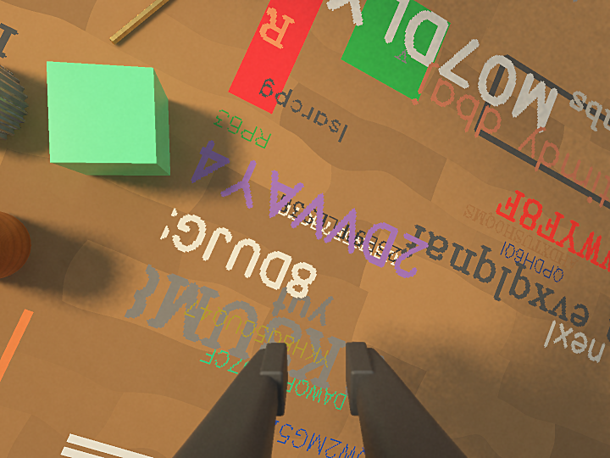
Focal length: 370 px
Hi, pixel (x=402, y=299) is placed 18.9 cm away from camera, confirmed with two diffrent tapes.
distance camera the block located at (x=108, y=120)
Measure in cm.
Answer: 12.8cm.
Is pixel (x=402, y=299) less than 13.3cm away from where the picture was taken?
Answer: No.
